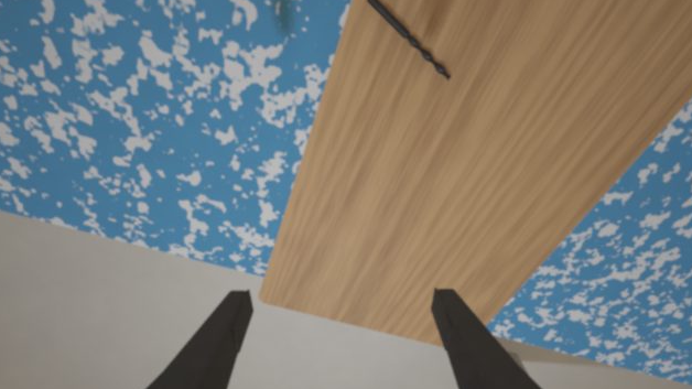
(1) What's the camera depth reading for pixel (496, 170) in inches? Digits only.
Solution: 8.6
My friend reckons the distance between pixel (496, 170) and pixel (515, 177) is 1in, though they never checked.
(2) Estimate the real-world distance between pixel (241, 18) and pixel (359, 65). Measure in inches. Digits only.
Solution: 3
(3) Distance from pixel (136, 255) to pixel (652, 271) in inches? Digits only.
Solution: 56.7
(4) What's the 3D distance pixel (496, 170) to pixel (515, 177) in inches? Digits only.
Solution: 0.7
